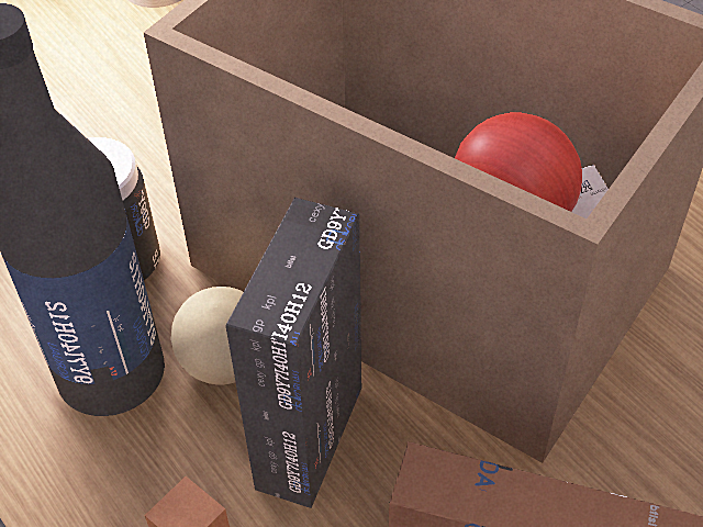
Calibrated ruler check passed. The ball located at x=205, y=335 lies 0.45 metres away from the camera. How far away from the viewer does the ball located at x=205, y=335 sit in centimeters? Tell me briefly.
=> The distance between the lens and the ball located at x=205, y=335 is 45 centimetres.
